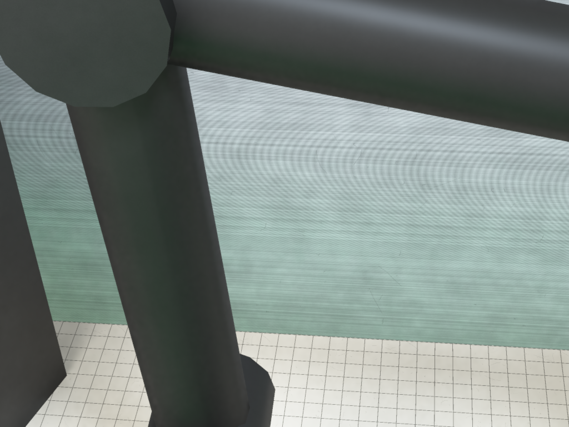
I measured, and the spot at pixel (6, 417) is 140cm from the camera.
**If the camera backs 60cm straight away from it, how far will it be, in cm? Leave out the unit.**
200

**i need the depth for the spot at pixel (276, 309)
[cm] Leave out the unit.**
186.1

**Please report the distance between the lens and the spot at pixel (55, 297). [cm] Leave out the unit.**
190.7

